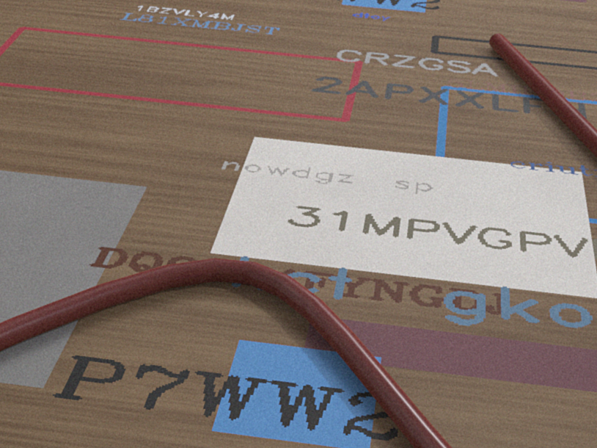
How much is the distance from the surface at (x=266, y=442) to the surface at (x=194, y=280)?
0.069 m
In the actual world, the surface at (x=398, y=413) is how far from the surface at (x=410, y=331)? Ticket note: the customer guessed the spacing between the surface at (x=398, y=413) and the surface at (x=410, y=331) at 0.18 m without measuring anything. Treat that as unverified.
0.044 m
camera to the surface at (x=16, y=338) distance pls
0.319 m
